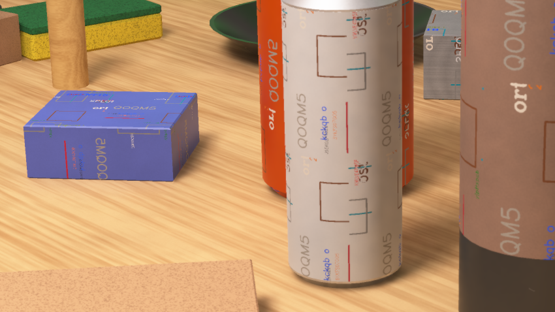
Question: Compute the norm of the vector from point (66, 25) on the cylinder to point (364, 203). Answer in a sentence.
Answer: My estimate is 390 millimeters.

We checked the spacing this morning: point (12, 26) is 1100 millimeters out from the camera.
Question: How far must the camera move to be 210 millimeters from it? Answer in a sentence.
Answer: It works out to 890 millimeters.

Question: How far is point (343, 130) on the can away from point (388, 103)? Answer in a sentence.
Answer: I get 24 millimeters.

